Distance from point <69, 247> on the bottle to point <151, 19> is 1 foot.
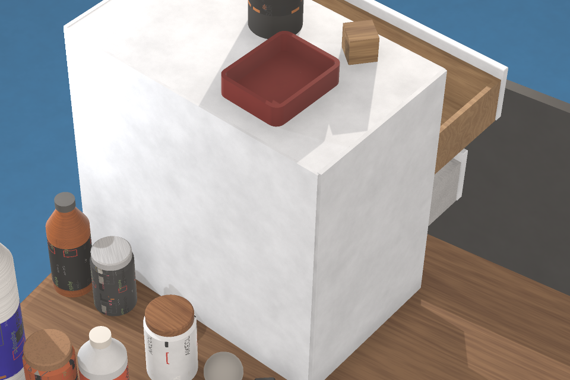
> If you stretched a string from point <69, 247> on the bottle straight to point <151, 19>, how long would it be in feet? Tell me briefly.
1 foot
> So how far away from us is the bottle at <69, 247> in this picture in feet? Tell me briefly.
6 feet.
